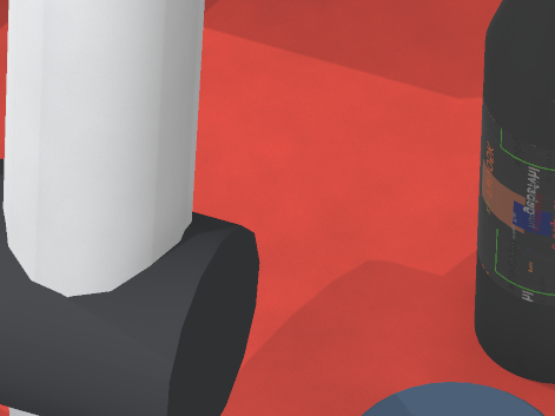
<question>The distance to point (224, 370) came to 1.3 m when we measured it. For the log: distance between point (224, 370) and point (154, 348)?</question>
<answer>0.06 m</answer>
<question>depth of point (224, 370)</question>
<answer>1.3 m</answer>
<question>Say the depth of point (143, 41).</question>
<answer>1.2 m</answer>
